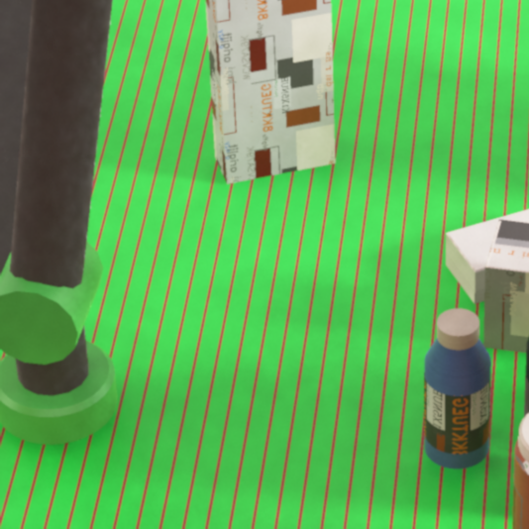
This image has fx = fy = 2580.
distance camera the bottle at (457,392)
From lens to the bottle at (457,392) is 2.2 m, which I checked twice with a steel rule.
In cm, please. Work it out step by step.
Depth ~ 220.0 cm (from the question)
So the depth is 220.0 cm.
